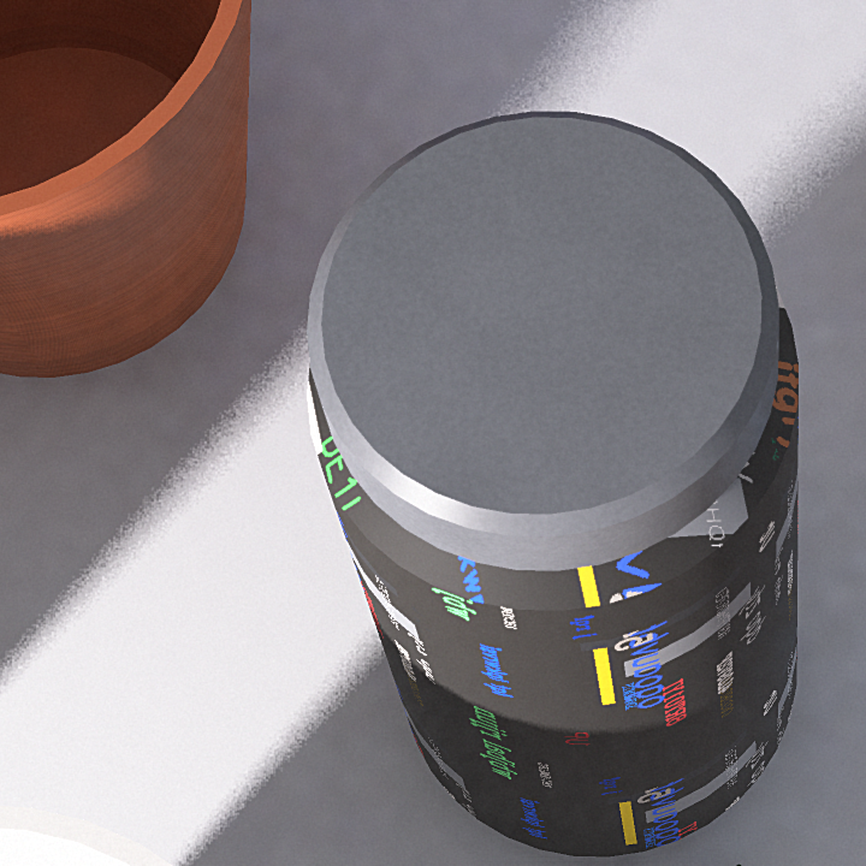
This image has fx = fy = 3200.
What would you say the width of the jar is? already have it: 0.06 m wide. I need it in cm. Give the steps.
Actual size ≈ 6.0 cm (given)
No estimate is needed, so the answer is 6.0 cm.
